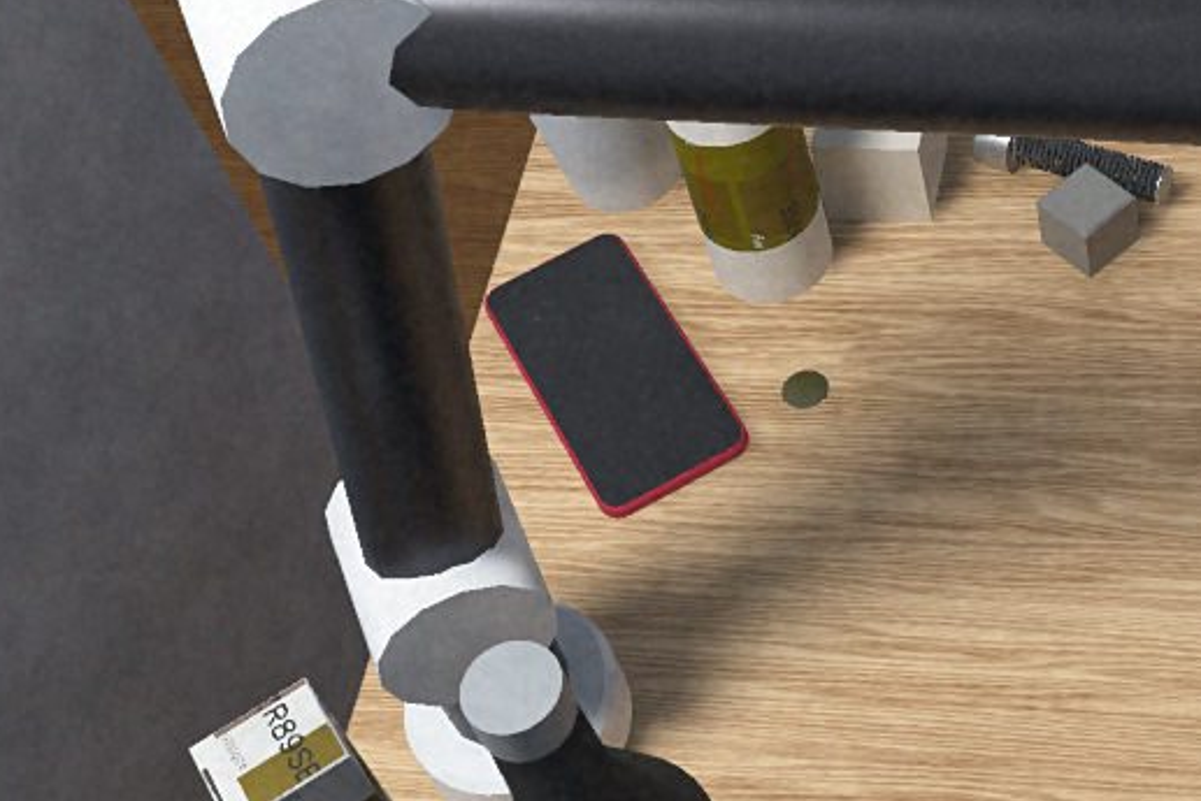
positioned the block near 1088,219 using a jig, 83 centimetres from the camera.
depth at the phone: 84.7 centimetres
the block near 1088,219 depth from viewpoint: 83 centimetres
